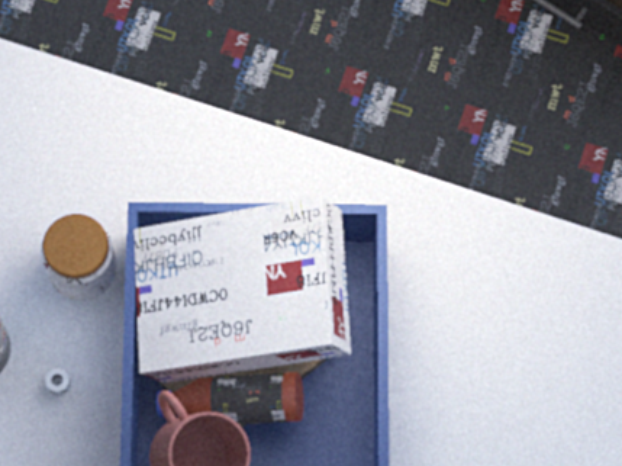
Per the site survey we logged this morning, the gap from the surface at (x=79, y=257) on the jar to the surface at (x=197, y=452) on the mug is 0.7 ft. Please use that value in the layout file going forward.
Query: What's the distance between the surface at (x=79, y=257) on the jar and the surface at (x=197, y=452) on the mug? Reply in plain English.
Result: The direct distance between the surface at (x=79, y=257) on the jar and the surface at (x=197, y=452) on the mug works out to 0.7 ft.
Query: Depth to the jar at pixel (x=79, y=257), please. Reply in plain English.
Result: The distance between the lens and the jar at pixel (x=79, y=257) is 6.7 ft.
